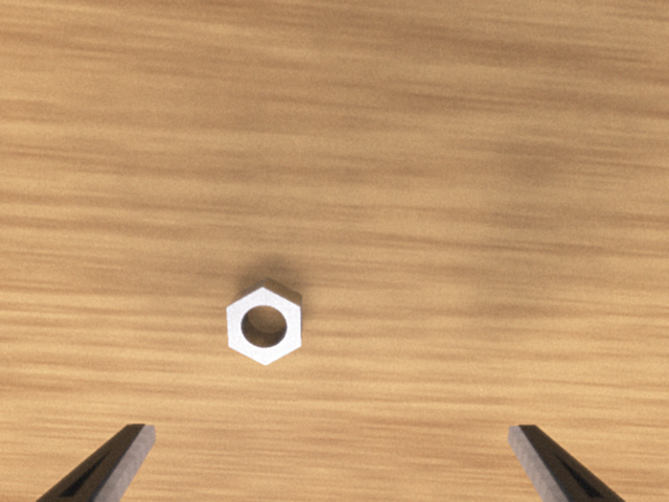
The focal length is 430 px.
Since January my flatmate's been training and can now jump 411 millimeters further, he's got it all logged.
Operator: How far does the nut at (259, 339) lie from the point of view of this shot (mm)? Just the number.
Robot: 122
